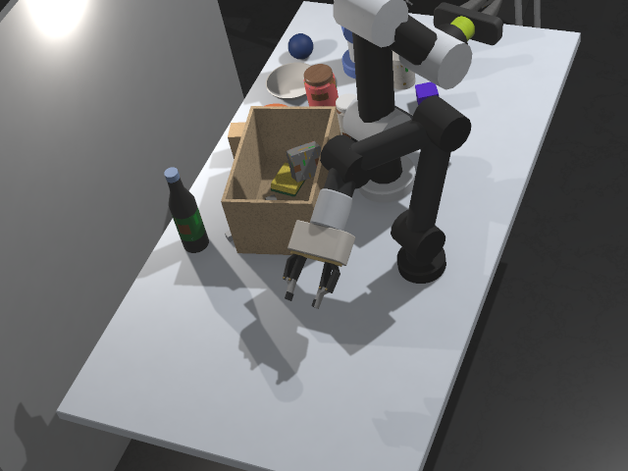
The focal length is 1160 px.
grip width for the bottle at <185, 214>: 0.06 m.
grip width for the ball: 0.07 m.
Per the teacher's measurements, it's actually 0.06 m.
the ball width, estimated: 0.06 m.
